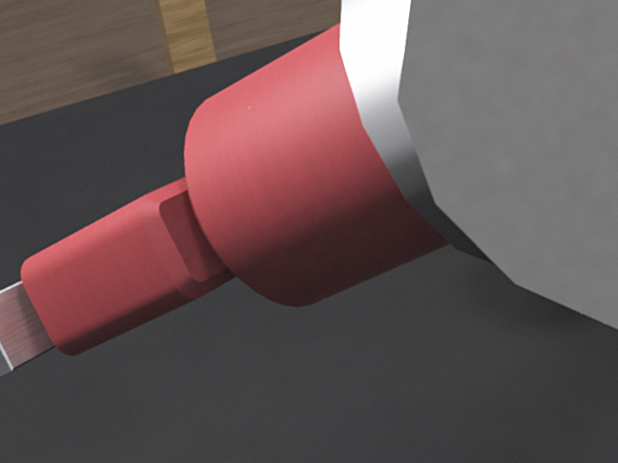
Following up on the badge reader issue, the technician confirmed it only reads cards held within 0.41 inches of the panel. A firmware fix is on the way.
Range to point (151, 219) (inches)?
14.5
